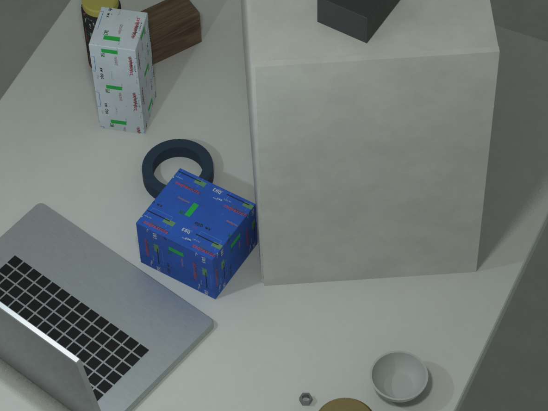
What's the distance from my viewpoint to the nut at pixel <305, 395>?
2.76m, roughly.
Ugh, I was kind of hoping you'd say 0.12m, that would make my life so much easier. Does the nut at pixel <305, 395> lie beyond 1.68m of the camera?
Yes.
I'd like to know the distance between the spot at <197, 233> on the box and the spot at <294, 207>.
About 0.17m, straight-line.
